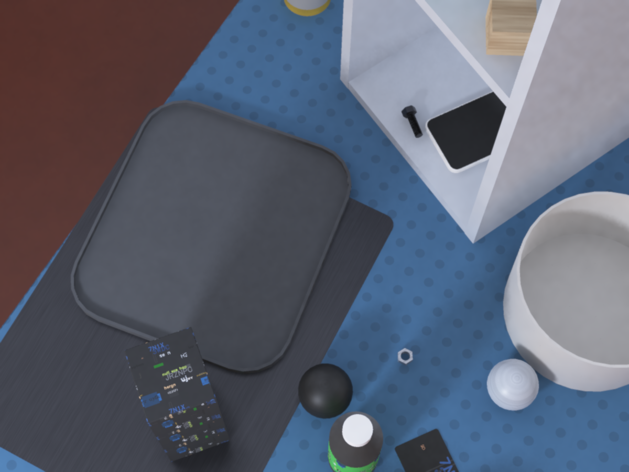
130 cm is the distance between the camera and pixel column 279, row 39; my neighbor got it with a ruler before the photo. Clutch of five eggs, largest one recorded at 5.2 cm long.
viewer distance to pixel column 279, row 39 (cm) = 130
